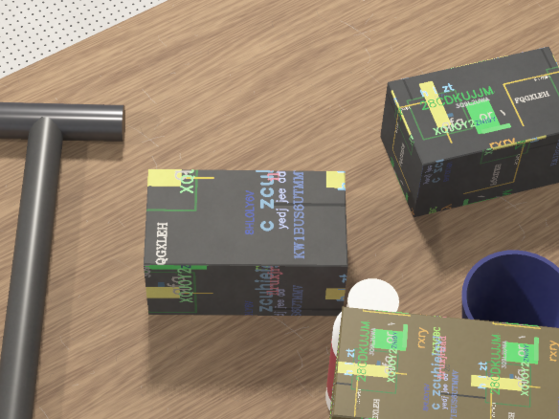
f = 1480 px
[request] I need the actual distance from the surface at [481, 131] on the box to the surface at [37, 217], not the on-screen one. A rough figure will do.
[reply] 0.31m
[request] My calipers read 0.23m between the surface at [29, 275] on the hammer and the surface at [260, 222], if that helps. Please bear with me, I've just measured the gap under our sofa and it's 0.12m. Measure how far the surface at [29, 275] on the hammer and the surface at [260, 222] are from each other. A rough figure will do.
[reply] 0.23m
